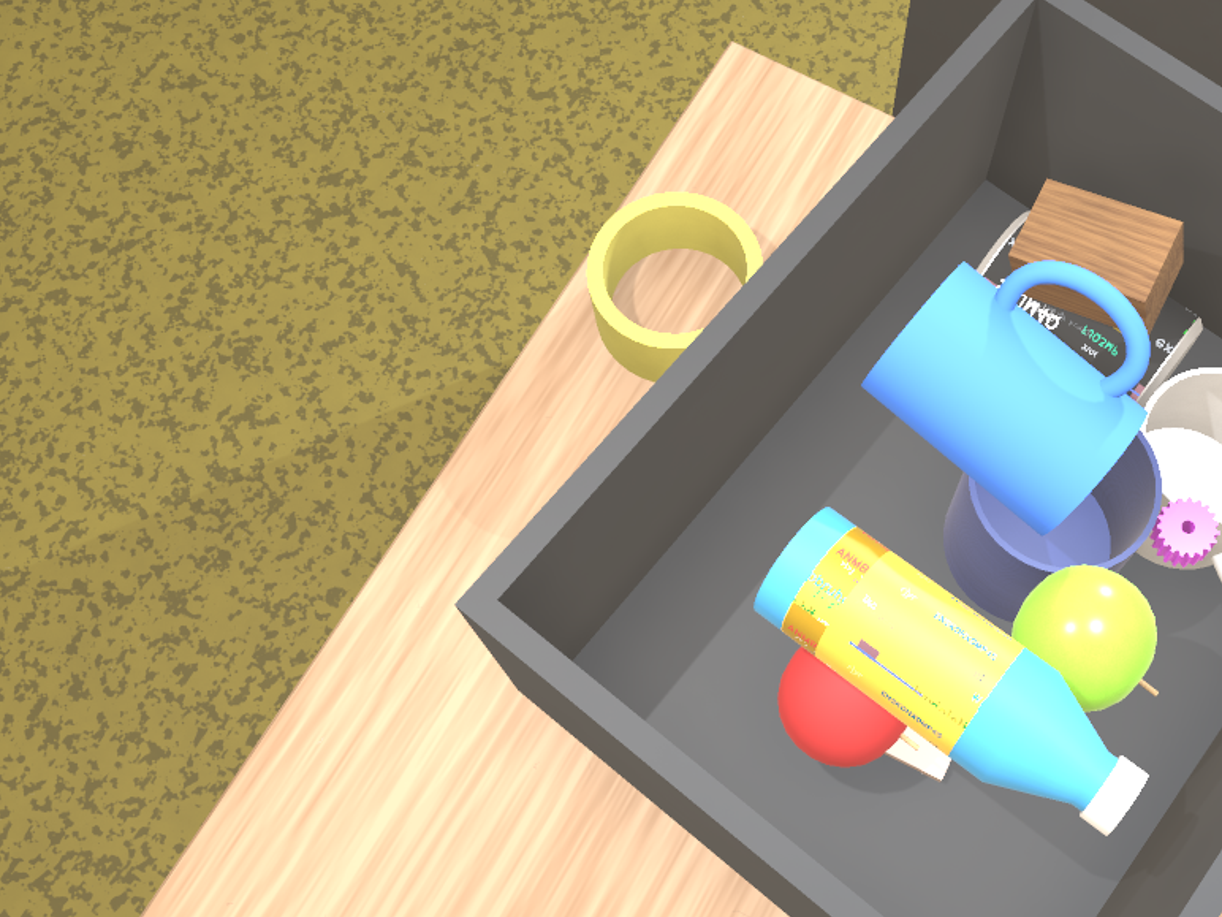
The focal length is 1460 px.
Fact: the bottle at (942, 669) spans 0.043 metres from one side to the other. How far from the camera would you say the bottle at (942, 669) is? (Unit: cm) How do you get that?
Physical size ~ 4.3 cm (from the question)
Opposite edges: (917, 732), (994, 626)
Size in the image = sqrt((994 - 917)**2 + (732 - 626)**2) = 131 px
Distance = focal length * physical size / size in the image = 1460 * 4.3 / 131 = 47.9 cm
